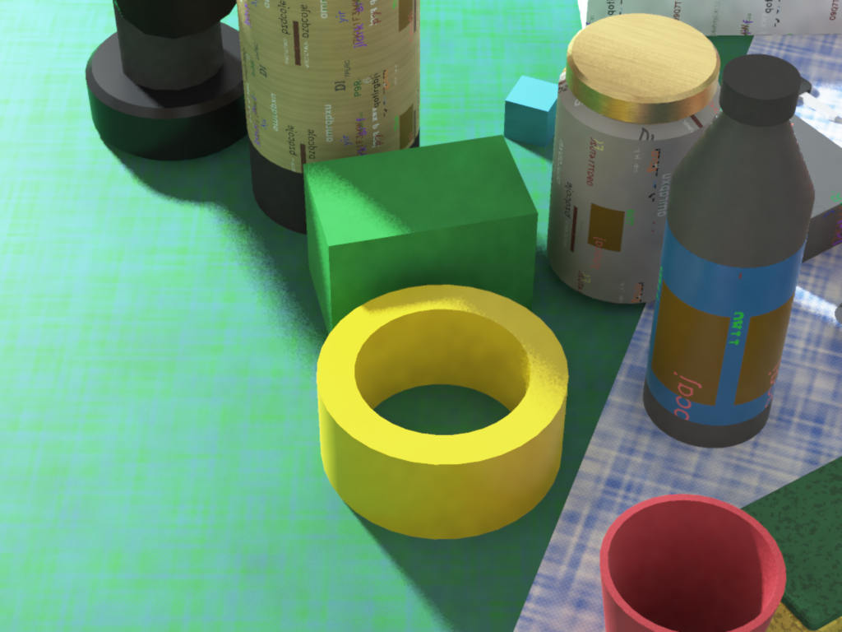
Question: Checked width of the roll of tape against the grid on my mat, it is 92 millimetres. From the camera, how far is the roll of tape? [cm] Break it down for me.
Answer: Actual span ~ 9.2 cm (given)
Edge pixels: (319, 411), (565, 411)
Apparent span = 565 - 319 = 246 px
Focal length ~ 1700 px
Distance = focal length * actual span / apparent span = 1700 * 9.2 / 246 = 63.6 cm
